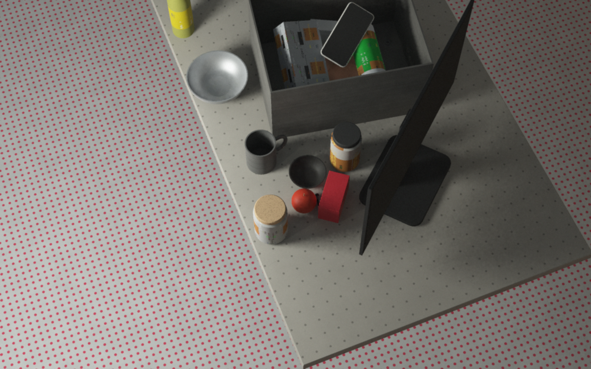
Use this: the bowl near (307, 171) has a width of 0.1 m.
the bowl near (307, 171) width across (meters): 0.1
